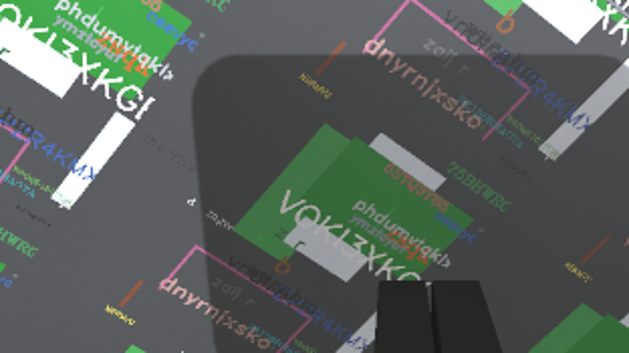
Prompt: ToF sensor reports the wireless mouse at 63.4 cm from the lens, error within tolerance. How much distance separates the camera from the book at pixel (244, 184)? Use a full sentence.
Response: The depth of the book at pixel (244, 184) is 15.4 cm.

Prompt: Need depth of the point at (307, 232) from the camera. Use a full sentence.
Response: The depth of the point at (307, 232) is 15.8 cm.

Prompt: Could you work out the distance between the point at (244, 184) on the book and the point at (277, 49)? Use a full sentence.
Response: As the crow flies, the point at (244, 184) on the book to the point at (277, 49) is 2.2 cm.

